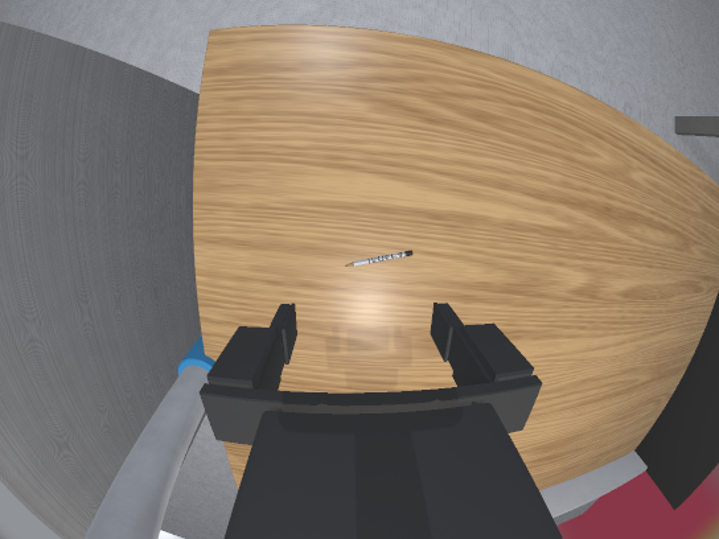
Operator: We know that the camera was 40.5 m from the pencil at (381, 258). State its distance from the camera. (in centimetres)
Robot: Roughly 40.5 cm. The 40.5 m figure must have the wrong number or unit.
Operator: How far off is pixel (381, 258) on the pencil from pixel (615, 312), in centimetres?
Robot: 53.9 cm
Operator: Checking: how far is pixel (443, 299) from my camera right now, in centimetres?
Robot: 43.9 cm
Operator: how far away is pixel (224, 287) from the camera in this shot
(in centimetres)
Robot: 41.5 cm
